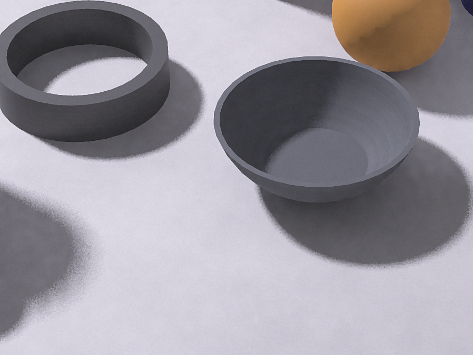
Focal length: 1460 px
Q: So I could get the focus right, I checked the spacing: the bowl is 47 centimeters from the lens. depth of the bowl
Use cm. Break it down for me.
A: Distance = 47.0 cm, as given
So the depth is 47.0 cm.
